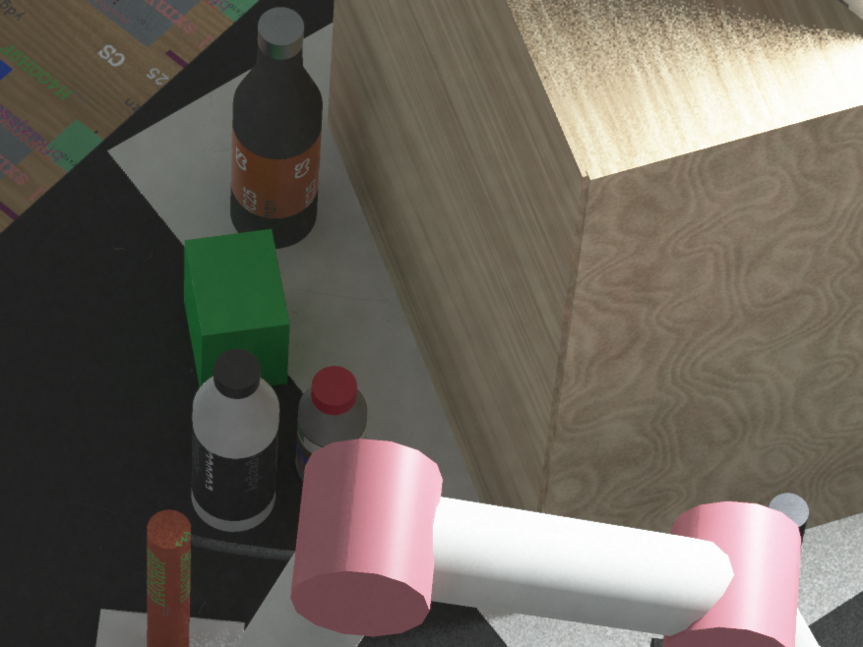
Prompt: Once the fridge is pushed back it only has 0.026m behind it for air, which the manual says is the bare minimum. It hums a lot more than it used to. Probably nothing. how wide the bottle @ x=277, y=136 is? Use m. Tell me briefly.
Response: Probably around 0.06m.

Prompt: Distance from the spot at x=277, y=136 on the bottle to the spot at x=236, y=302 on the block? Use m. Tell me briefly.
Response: About 0.11m apart.

